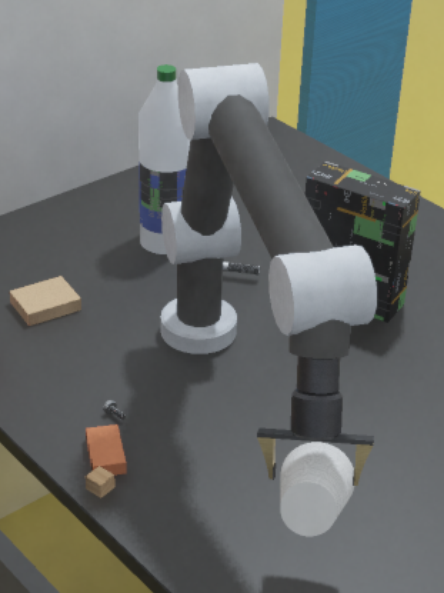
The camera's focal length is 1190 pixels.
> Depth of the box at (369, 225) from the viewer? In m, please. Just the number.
1.77
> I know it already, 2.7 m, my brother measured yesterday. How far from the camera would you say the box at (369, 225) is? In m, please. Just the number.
2.7
